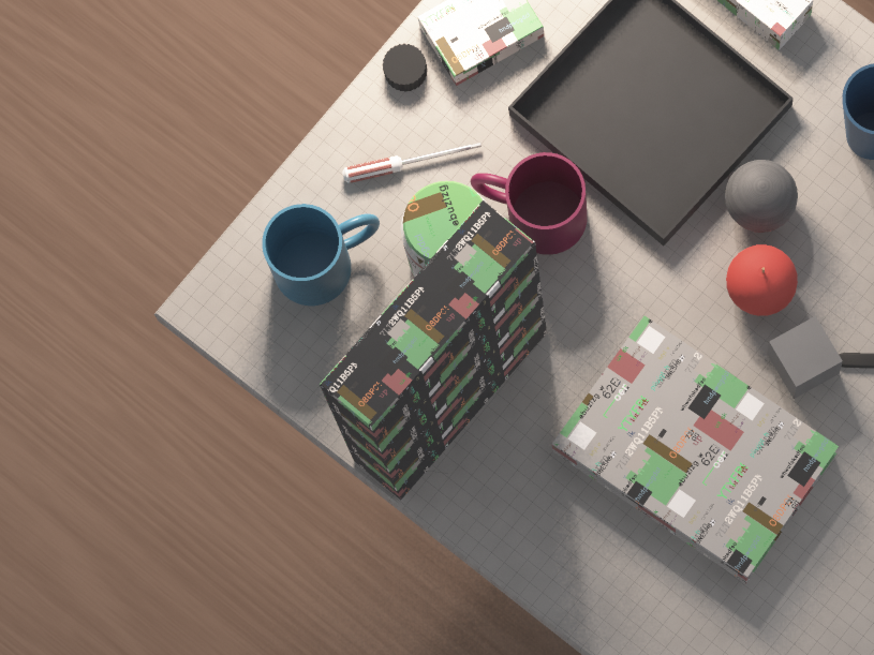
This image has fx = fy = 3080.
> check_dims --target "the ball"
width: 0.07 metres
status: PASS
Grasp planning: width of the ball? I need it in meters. 0.07 m.
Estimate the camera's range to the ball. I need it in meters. 2.99 m.
